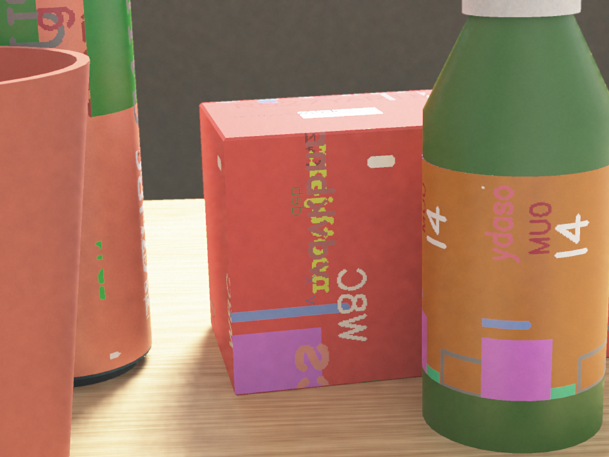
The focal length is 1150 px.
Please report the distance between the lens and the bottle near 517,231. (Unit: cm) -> 29 centimeters or so.
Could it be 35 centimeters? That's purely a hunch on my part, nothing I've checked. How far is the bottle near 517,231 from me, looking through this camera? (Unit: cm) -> Roughly 29 centimeters from the viewpoint.
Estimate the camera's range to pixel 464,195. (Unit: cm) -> Somewhere near 29 centimeters.
